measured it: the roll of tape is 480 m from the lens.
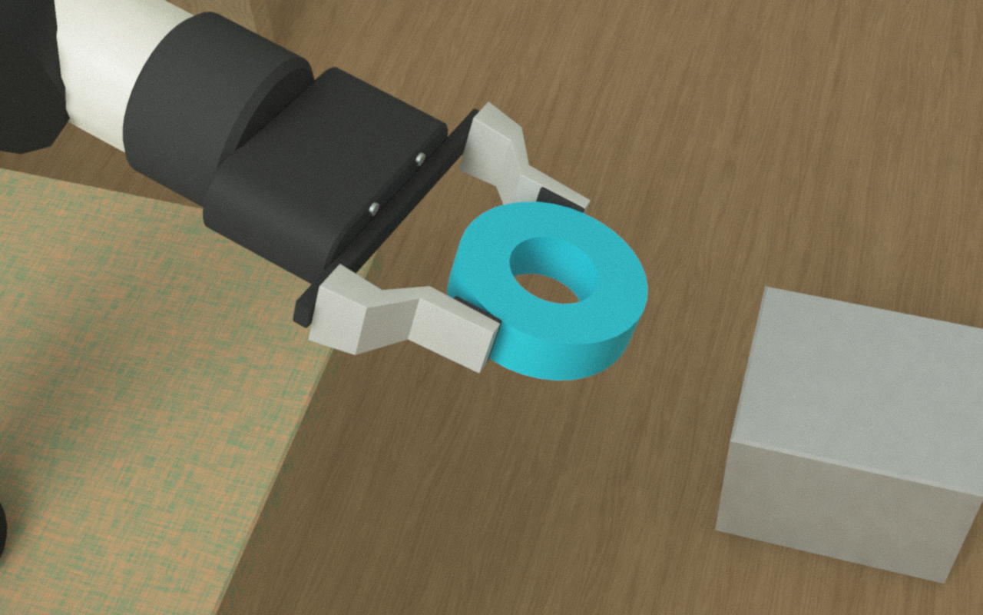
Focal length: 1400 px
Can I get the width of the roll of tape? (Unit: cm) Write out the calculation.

480 m can't be right, so I'll go by the picture.
Distance from the camera: about 47.7 cm
Edges: (456, 256), (635, 325)
Apparent size = sqrt((635 - 456)^2 + (325 - 256)^2) = 192 px
True size = distance from the camera * apparent size / focal length = 47.7 * 192 / 1400 = 6.5 cm
